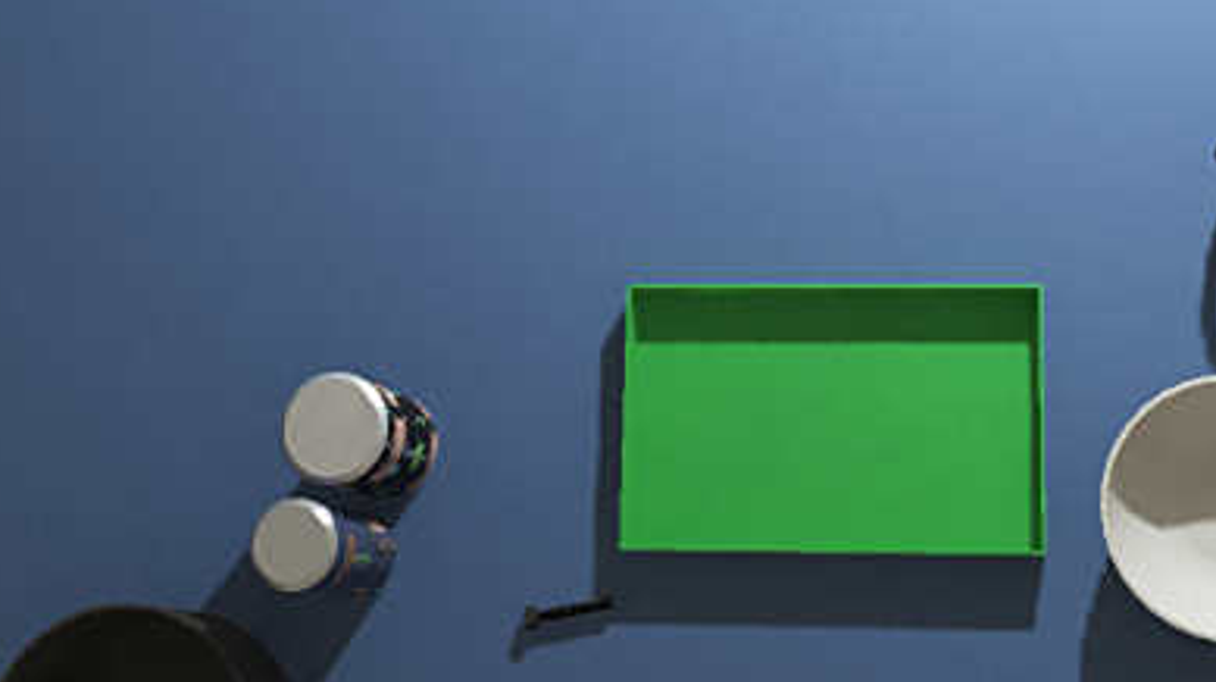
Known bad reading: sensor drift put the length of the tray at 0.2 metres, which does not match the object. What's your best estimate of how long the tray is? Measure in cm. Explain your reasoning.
Depth ≈ 144.0 cm
Opposite edges: (623, 420), (1042, 420)
Apparent size = 1042 - 623 = 419 px
Focal length ≈ 2300 px
Real size = depth × apparent size / focal length = 144.0 × 419 / 2300 = 26.2 cm
